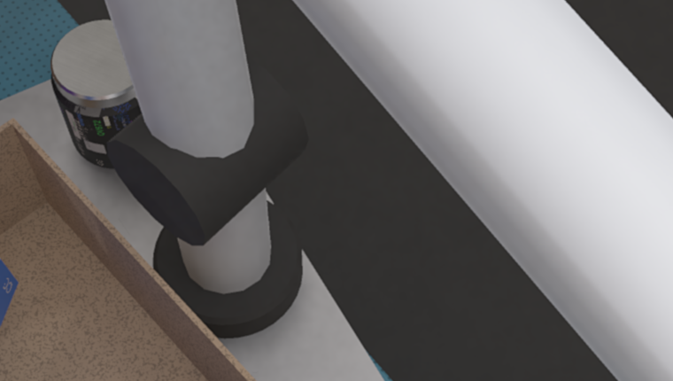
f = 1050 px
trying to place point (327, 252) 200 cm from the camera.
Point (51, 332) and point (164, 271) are 10.3 cm apart.
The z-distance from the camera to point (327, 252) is 156 cm.
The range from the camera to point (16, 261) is 85.9 cm.
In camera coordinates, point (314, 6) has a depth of 35.4 cm.
